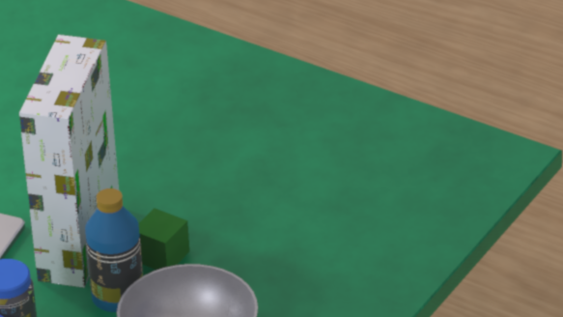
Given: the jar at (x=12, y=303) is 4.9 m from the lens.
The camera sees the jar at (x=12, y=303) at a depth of 4.9 m.
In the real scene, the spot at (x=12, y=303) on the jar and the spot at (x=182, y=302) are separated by 0.3 m, point to point.
